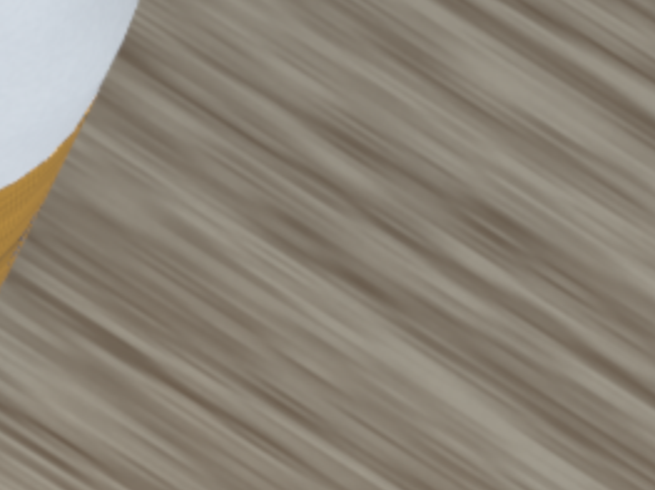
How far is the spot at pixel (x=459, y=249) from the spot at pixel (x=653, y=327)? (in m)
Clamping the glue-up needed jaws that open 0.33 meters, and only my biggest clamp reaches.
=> roughly 0.023 meters
